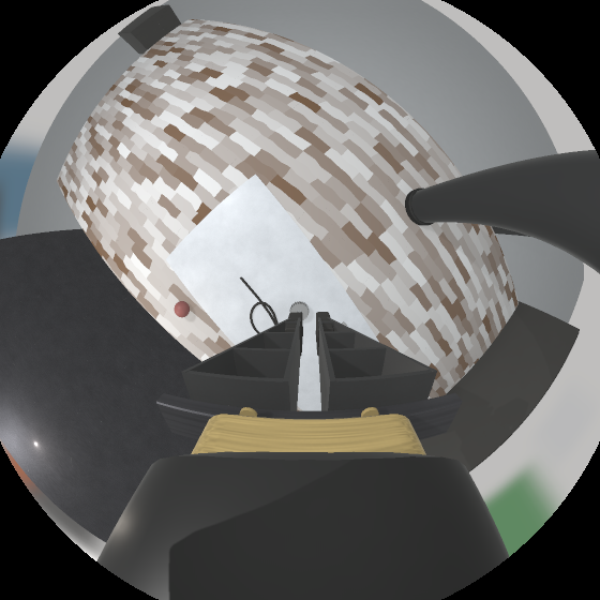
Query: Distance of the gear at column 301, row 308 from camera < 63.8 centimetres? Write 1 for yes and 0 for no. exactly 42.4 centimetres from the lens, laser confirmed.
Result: 1
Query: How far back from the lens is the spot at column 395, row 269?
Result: Approx. 42.1 centimetres.
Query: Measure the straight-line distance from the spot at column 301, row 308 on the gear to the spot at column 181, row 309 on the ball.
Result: Approx. 26.6 centimetres.
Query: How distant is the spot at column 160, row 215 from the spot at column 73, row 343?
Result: Approx. 50.5 centimetres.
